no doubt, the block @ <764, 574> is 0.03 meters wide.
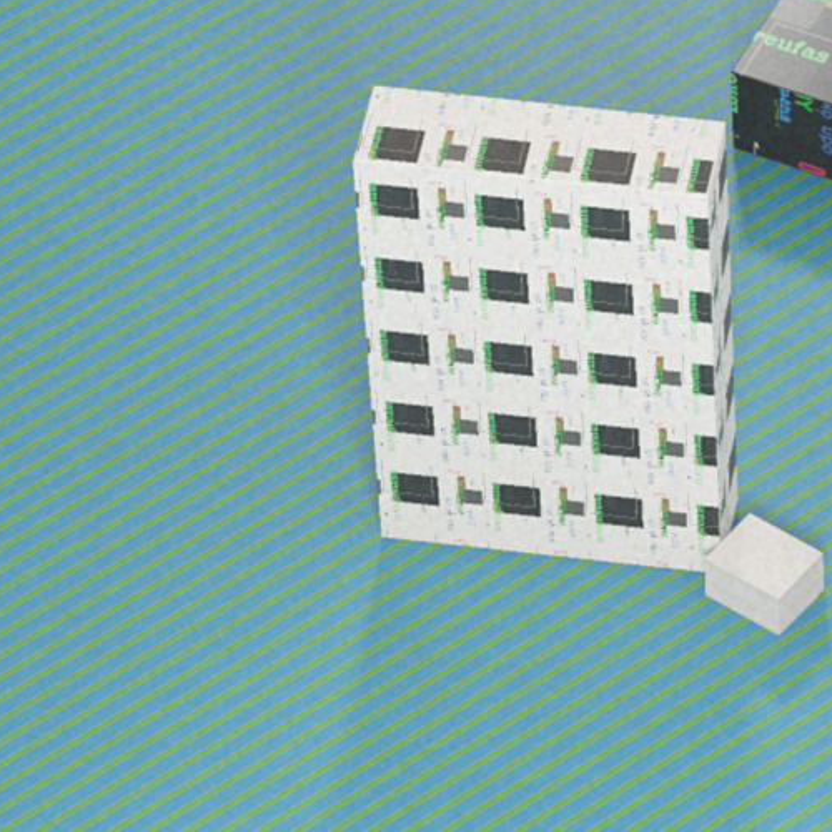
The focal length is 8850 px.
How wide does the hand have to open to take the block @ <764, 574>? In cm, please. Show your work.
Actual size = 3.0 cm (as stated)
No estimate is needed, so the answer is 3.0 cm.
